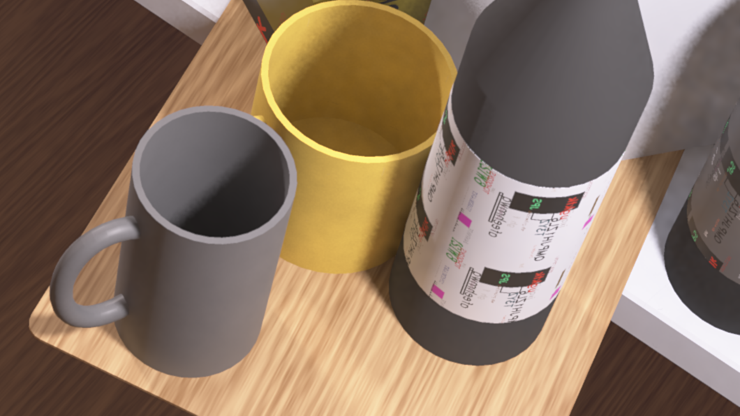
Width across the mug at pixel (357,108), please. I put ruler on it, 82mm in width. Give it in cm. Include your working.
Actual size = 8.2 cm (your figure)
Answer: 8.2 cm
